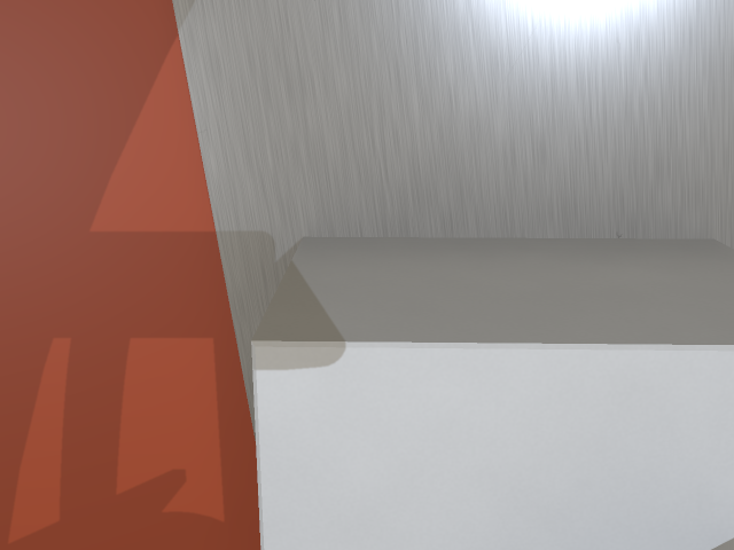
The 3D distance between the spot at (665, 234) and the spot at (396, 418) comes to 11.8 centimetres.
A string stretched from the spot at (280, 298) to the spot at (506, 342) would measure 5 centimetres.
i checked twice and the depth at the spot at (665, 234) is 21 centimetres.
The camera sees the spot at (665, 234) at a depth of 21 centimetres.
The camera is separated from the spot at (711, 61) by 19.7 centimetres.
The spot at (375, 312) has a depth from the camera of 14.6 centimetres.
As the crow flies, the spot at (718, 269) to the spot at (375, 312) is 8.9 centimetres.
